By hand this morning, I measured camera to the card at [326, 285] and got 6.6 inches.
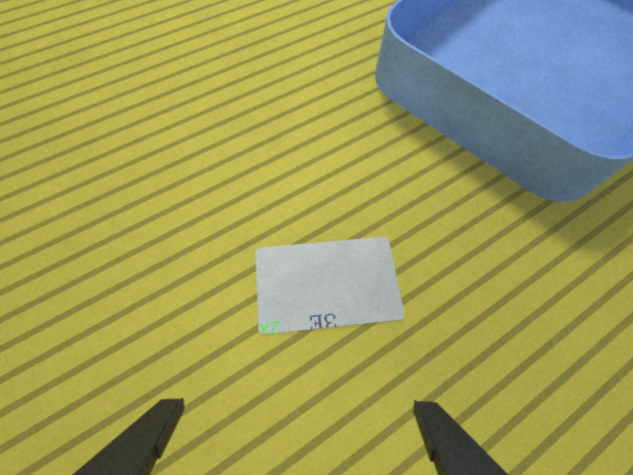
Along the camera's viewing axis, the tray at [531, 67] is 9.1 inches out.
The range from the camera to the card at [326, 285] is 6.6 inches.
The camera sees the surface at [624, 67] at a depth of 9.2 inches.
